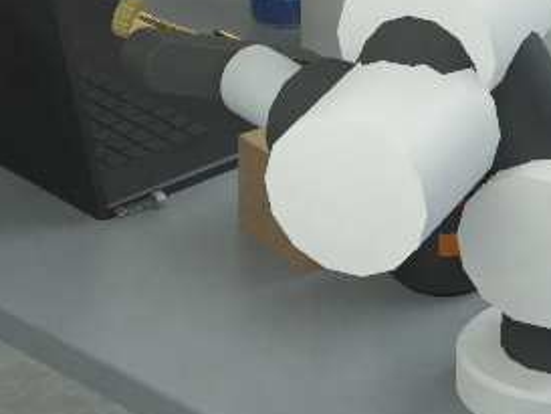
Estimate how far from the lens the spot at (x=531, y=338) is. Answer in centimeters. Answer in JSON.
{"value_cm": 233}

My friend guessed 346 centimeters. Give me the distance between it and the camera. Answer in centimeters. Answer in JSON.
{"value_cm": 233}

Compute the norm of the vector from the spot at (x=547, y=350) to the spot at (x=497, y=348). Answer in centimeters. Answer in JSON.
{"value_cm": 5}

